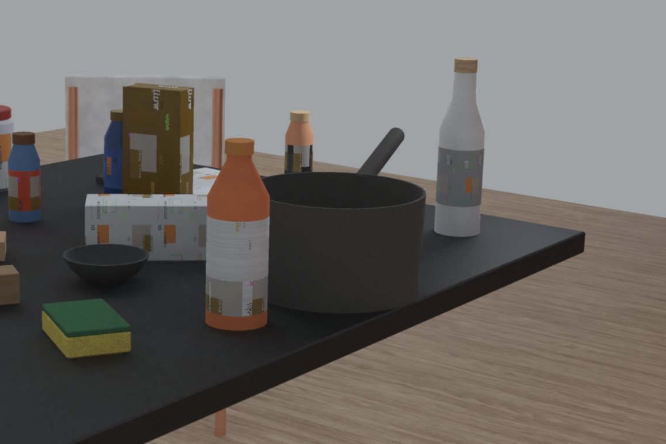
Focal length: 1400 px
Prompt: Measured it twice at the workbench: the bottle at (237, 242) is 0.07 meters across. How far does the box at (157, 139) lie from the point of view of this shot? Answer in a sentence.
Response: The depth of the box at (157, 139) is 2.09 meters.

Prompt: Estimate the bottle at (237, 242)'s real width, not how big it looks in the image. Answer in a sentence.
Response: The width across the bottle at (237, 242) works out to 0.07 meters.

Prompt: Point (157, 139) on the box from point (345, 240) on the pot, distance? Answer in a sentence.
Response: The vector from point (157, 139) on the box to point (345, 240) on the pot has a length of 0.55 meters.

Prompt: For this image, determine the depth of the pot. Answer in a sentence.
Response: The pot has a depth from the camera of 1.62 meters.

